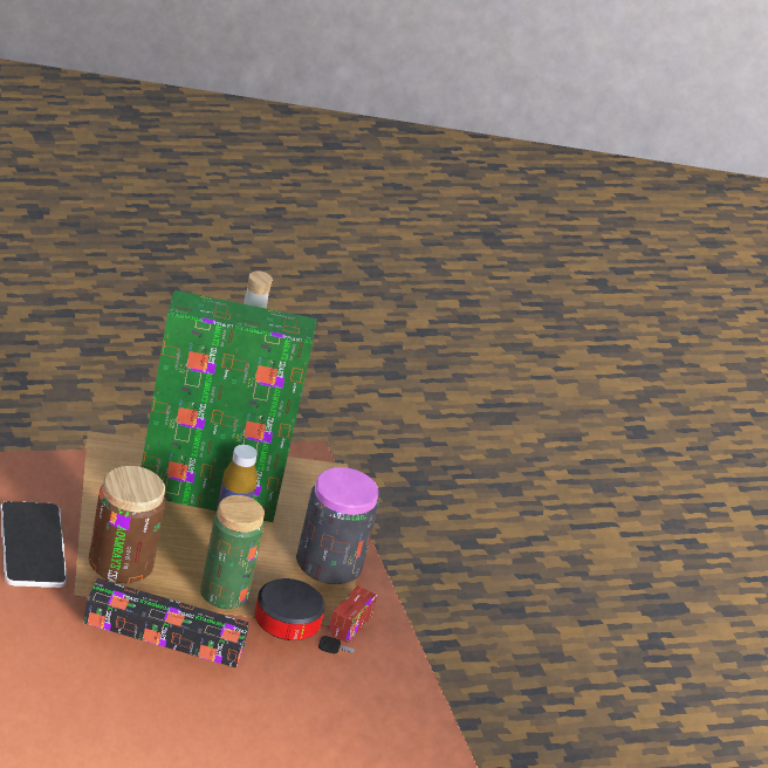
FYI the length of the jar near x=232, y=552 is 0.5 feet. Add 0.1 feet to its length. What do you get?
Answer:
0.6 feet
